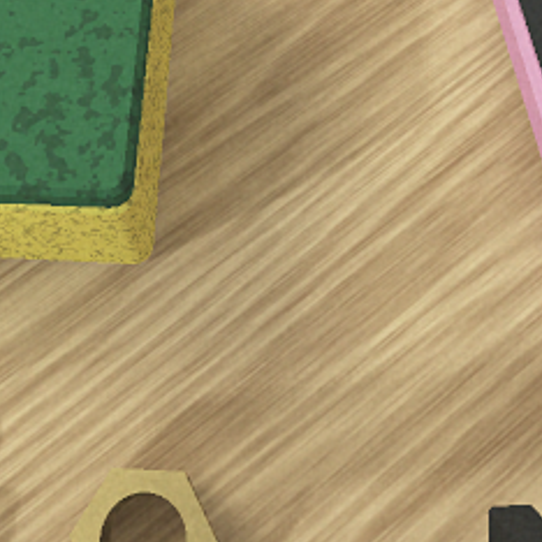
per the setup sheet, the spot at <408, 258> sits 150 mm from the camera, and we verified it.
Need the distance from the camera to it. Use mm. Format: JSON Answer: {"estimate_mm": 150}
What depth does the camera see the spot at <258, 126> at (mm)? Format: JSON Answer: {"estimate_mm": 156}
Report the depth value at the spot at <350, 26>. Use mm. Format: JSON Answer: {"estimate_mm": 163}
